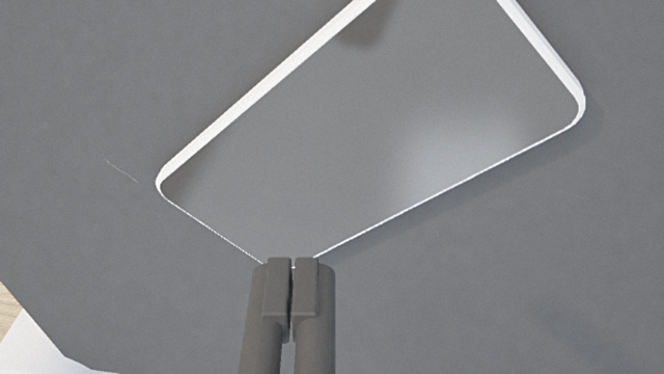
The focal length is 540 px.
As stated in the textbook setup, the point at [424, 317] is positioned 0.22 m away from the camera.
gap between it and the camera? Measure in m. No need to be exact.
0.22 m
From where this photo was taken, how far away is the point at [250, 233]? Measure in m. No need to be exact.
around 0.19 m
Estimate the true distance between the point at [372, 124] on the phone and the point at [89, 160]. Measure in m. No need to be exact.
around 0.1 m
